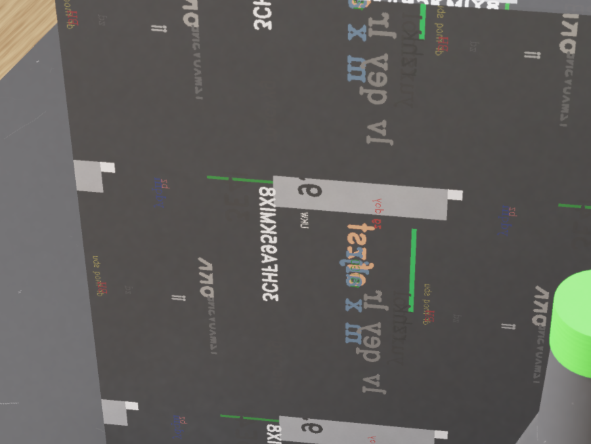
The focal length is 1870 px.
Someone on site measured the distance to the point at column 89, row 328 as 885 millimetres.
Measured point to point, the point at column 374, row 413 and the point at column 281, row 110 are 156 millimetres apart.
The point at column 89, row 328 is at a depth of 885 millimetres.
